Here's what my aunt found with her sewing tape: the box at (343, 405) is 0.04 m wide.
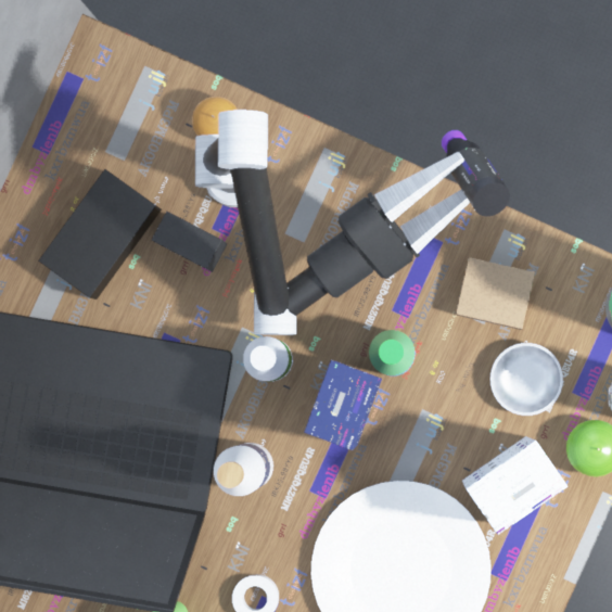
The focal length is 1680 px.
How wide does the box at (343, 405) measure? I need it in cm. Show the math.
Physical size ≈ 4.0 cm (given)
Answer: 4.0 cm
